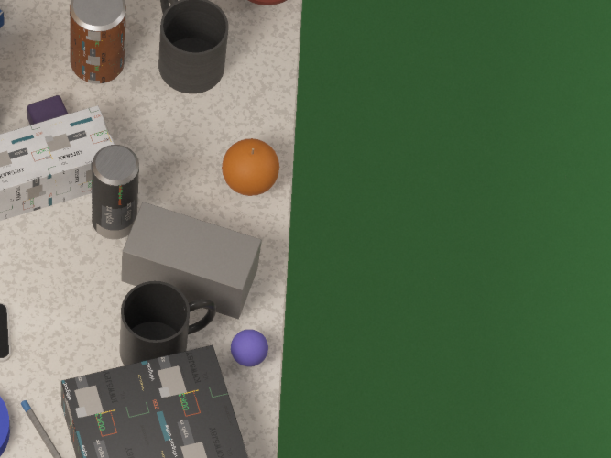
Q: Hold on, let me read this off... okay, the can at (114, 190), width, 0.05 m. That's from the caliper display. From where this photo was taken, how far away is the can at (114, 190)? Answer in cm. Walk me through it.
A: Physical size ≈ 5.0 cm (as stated)
Endpoints: (92, 191), (137, 191)
Size in pixels = 137 − 92 = 45 px
Focal length ≈ 2320 px
Depth = focal length × physical size / size in pixels = 2320 × 5.0 / 45 = 257.8 cm
